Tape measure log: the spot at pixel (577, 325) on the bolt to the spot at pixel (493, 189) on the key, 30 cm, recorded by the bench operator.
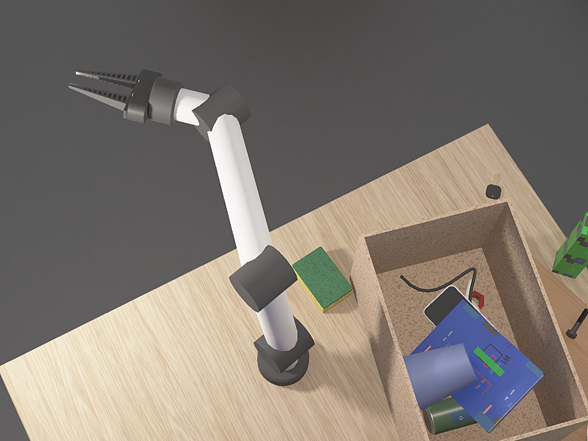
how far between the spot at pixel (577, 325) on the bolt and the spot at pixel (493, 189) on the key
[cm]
30 cm
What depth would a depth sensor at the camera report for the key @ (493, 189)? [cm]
approximately 197 cm
